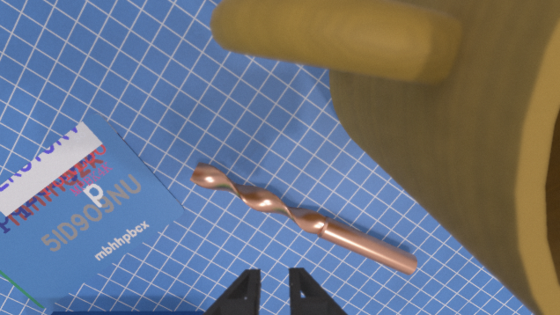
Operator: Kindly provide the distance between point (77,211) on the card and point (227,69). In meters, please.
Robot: 0.088 m.
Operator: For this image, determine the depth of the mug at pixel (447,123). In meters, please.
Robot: 0.045 m.
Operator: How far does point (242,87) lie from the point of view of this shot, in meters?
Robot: 0.127 m.
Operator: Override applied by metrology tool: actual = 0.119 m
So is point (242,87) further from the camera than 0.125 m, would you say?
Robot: No.
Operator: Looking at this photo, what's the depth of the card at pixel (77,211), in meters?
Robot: 0.13 m.
